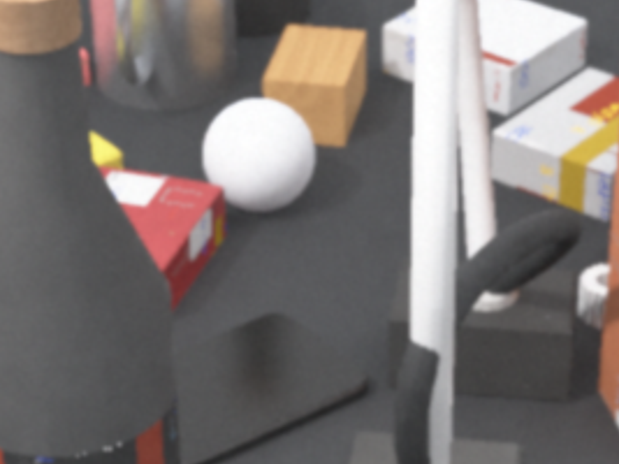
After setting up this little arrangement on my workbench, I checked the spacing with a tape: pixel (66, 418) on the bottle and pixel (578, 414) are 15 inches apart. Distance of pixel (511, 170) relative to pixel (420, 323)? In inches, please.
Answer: I get 21.4 inches.
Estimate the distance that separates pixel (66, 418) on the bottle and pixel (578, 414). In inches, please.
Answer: I get 15 inches.
